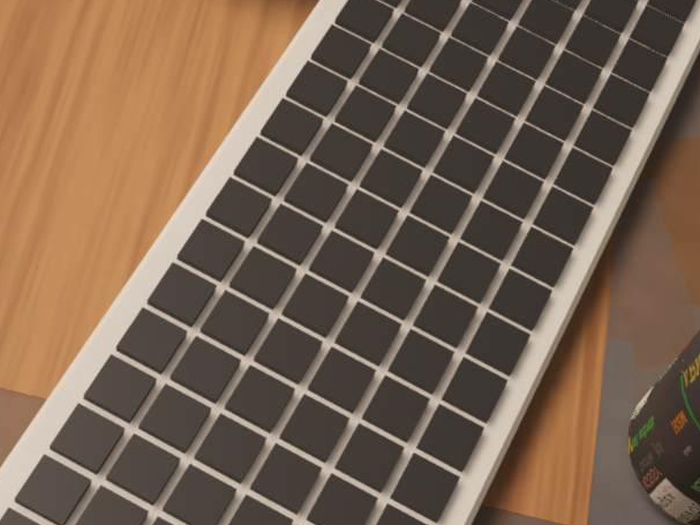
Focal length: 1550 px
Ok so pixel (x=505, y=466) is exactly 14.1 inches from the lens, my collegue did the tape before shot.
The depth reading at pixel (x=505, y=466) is 14.1 inches.
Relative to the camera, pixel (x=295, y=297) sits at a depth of 14 inches.
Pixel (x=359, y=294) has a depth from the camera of 14.3 inches.
